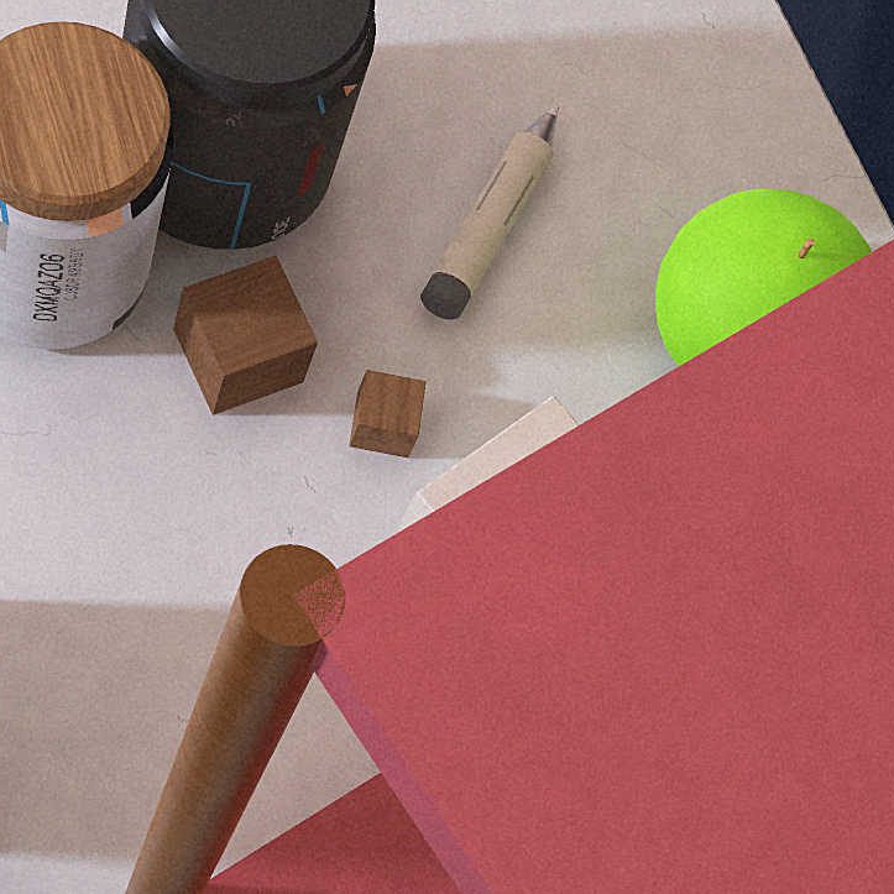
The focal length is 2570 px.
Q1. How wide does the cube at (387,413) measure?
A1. approx. 0.022 metres

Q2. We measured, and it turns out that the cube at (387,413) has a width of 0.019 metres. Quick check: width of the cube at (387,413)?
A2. 0.019 metres

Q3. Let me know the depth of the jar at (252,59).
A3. approx. 0.695 metres

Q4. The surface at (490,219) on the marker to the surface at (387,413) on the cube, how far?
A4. approx. 0.075 metres

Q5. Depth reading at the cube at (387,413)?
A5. approx. 0.745 metres

